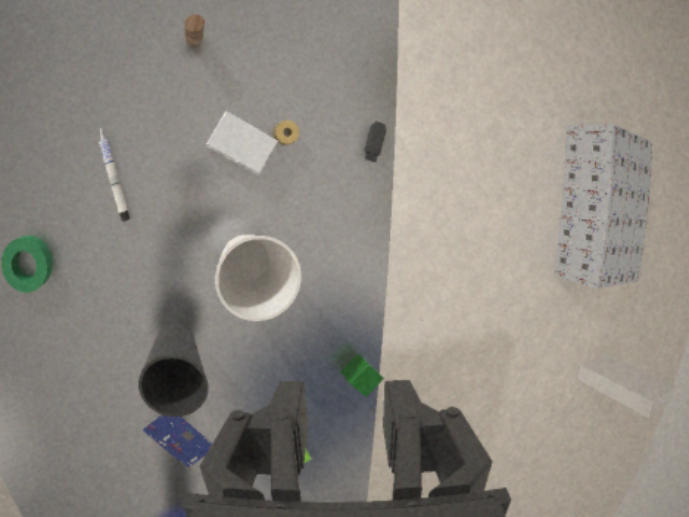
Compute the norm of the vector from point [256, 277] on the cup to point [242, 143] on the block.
About 14.8 centimeters, straight-line.
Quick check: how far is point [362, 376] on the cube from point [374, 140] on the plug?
Just about 28.7 centimeters.
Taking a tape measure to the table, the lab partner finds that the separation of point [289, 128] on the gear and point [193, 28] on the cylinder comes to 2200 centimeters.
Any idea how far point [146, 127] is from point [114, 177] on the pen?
The distance is about 6.2 centimeters.
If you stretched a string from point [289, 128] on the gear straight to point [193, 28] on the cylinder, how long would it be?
I think there's been a mix-up: it looks like 14.9 centimeters, not 2200 centimeters.
